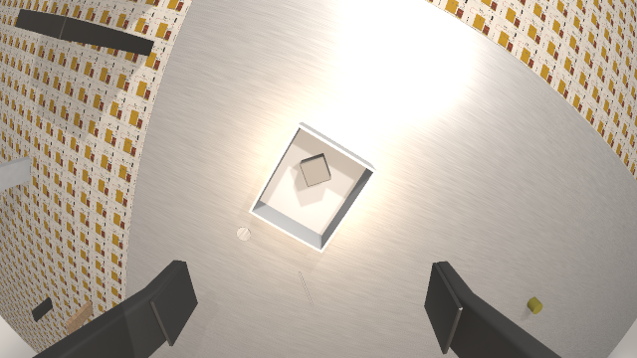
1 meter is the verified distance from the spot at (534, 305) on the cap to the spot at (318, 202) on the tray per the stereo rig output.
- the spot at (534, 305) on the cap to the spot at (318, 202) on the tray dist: 1 meter
